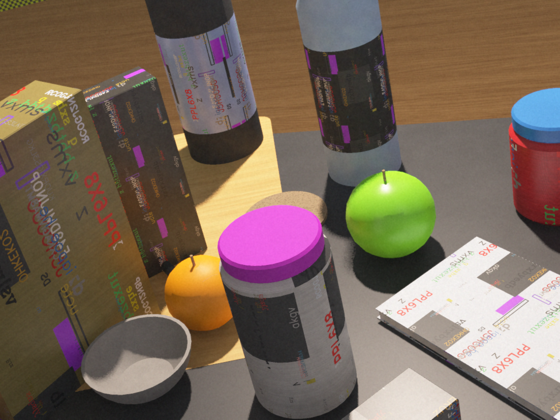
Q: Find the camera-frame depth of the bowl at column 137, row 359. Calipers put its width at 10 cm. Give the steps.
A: Actual span ≈ 10.0 cm (from the question)
Opposite edges: (88, 385), (189, 334)
Span in the image = sqrt((189 - 88)^2 + (385 - 334)^2) = 113 px
Focal length ≈ 890 px
Distance = focal length * actual span / span in the image = 890 * 10.0 / 113 = 78.8 cm
